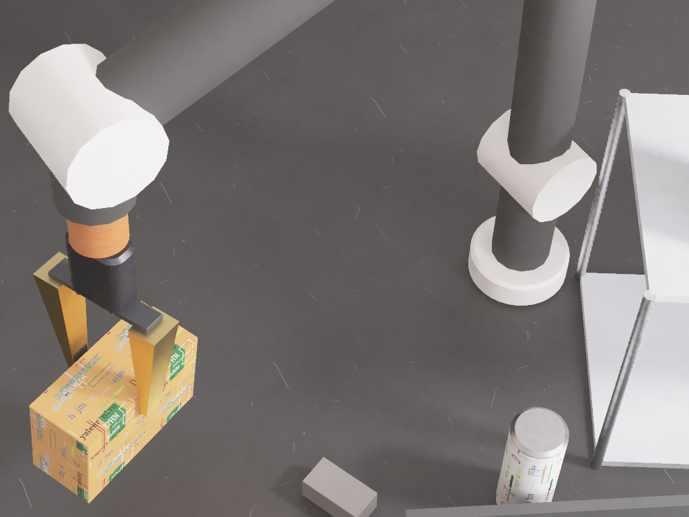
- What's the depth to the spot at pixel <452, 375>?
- 144.5 cm
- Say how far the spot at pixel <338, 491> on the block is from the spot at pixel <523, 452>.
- 19.2 cm
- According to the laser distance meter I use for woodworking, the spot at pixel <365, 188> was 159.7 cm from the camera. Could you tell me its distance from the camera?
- 159.7 cm
